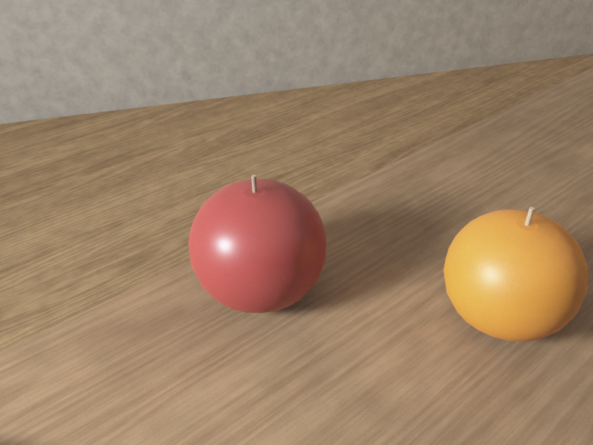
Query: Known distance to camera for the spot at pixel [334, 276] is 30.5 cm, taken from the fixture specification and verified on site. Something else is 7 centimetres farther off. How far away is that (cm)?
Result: 37.5 centimetres
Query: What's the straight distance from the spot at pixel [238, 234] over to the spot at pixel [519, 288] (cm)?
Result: approx. 12.5 centimetres
